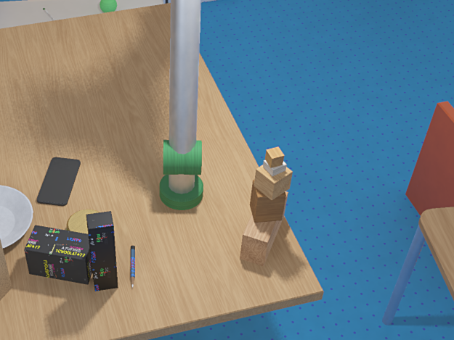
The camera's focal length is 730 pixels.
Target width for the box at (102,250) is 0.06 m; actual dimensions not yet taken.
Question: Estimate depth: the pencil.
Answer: 1.48 m

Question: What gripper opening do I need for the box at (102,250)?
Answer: 0.05 m

